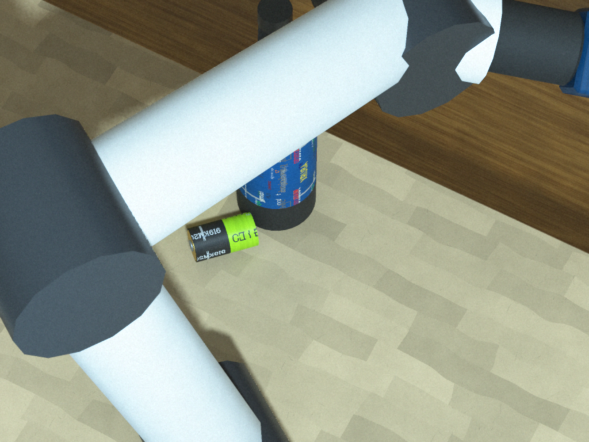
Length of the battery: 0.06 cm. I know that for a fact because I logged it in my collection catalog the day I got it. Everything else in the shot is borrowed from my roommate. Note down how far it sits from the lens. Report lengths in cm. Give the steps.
0.06 cm can't be right, so I'll go by the picture.
True span ≈ 6.4 cm
Edge pixels: (190, 245), (255, 228)
Apparent span = √((255 − 190)² + (245 − 228)²) = 67 px
Focal length ≈ 2300 px
Depth = focal length × true span / apparent span = 2300 × 6.4 / 67 = 219.7 cm
